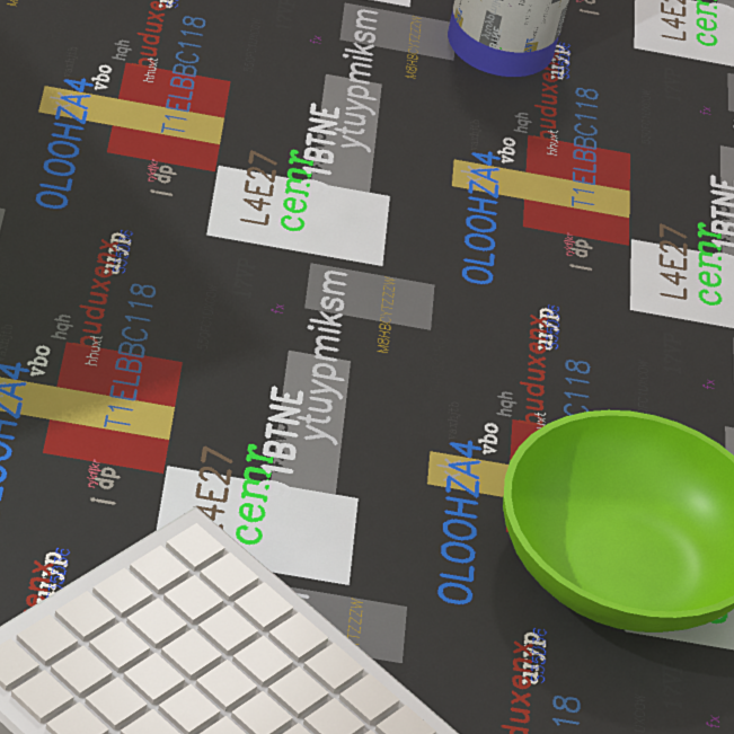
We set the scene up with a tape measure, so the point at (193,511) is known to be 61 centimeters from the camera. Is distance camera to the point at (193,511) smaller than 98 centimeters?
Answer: Yep.
